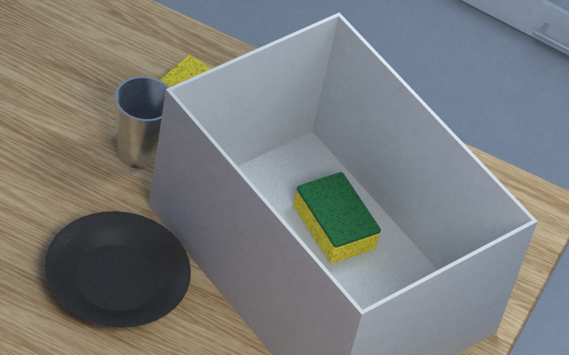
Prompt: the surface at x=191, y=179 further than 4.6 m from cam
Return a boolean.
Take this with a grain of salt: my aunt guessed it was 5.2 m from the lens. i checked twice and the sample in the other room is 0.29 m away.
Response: False

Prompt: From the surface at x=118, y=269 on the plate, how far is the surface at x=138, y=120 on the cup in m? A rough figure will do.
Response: The vector from the surface at x=118, y=269 on the plate to the surface at x=138, y=120 on the cup has a length of 0.2 m.

